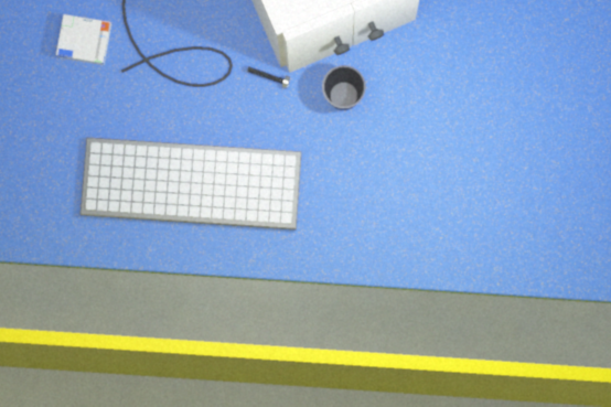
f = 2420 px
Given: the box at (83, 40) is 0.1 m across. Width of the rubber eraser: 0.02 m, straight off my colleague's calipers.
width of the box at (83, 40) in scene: 0.1 m
